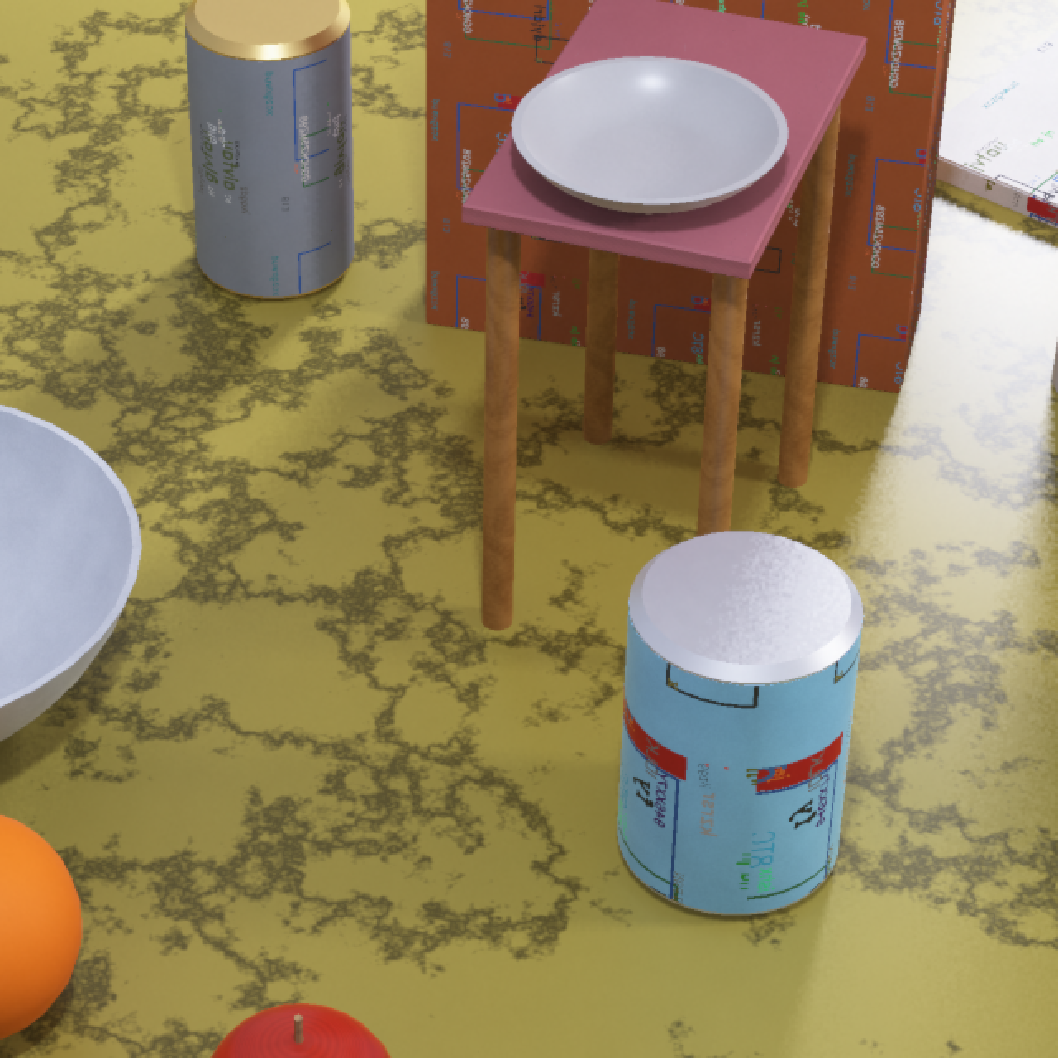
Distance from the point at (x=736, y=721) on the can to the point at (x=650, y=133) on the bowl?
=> 20.8 centimetres
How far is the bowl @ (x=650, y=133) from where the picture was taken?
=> 113.6 centimetres
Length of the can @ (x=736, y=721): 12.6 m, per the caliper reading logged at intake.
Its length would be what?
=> I think there's been a mix-up: it looks like 12.6 centimetres, not 12.6 m.
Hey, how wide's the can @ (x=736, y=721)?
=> 7.2 centimetres
